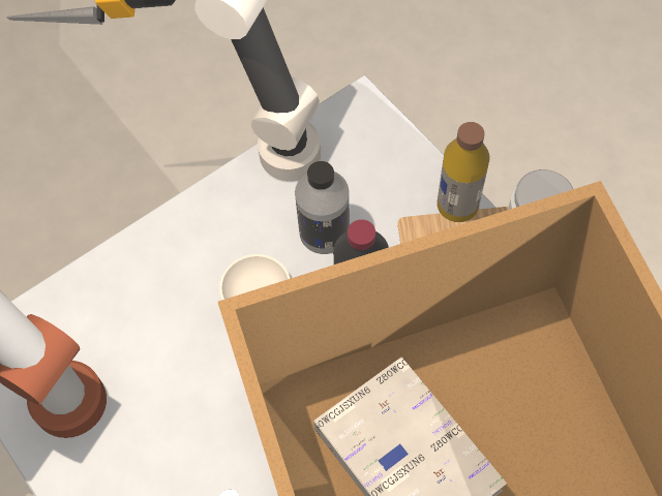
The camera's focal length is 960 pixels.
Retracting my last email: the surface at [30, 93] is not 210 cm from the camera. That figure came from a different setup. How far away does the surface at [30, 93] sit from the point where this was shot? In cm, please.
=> 237.4 cm.
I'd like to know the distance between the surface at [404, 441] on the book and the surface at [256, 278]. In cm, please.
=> My estimate is 27.6 cm.
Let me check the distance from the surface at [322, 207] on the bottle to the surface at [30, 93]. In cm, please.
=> Just about 151.4 cm.
